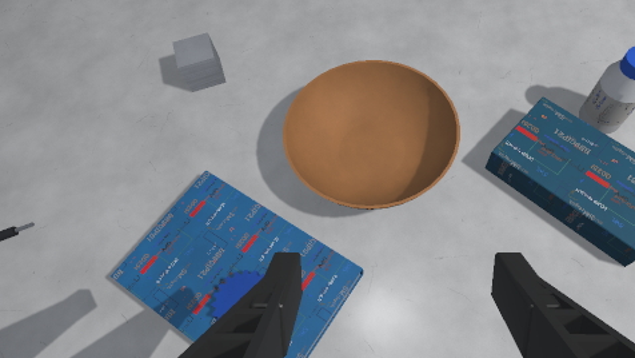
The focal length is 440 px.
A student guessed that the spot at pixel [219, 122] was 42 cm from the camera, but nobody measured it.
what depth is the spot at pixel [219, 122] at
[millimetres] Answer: Approx. 512 millimetres.
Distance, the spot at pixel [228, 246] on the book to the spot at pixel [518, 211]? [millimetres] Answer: Approx. 282 millimetres.
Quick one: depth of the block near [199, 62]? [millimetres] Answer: Approx. 503 millimetres.
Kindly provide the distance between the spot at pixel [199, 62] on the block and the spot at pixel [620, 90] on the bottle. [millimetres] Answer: Approx. 431 millimetres.
